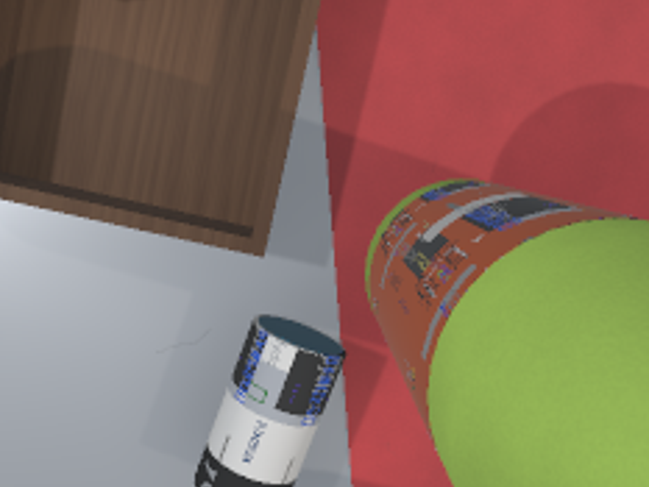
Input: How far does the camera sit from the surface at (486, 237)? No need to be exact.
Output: Depth: 15cm.
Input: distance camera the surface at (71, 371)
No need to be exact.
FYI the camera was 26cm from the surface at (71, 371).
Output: That's 26cm.
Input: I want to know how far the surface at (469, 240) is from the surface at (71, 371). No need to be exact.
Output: I get 16cm.
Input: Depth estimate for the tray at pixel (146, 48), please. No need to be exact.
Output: The depth is 24cm.
